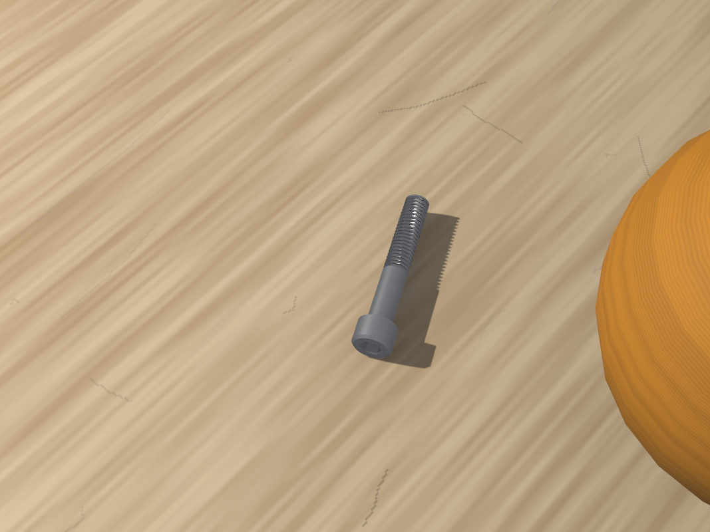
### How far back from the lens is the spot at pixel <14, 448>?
Approximately 248 millimetres.

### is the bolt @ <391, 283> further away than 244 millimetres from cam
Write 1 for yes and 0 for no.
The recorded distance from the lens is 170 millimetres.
0

